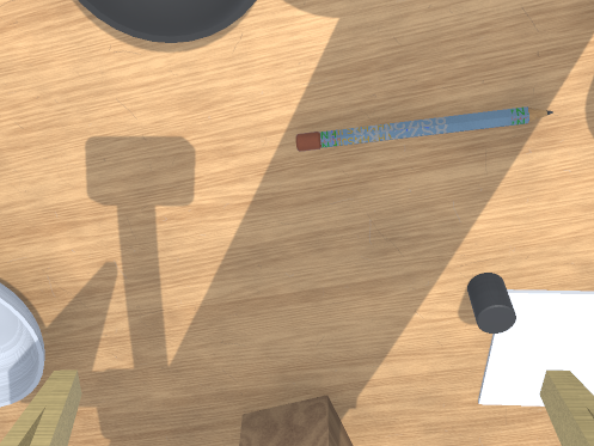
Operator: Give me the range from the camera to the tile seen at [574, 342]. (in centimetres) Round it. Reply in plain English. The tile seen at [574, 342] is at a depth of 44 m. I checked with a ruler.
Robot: I think there's been a mix-up: it looks like 44 cm, not 44 m.
